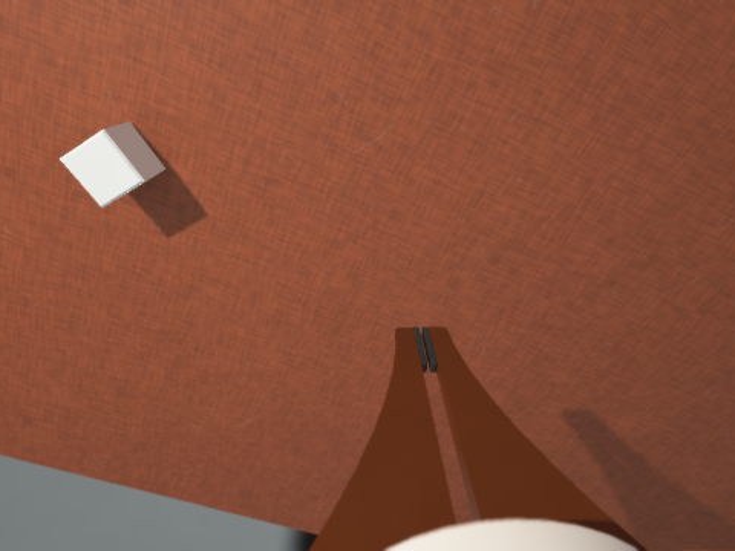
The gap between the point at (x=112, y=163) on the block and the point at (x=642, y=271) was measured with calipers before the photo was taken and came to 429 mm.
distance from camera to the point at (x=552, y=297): 392 mm
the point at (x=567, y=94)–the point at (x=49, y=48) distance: 363 mm
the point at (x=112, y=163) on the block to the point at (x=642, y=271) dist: 429 mm
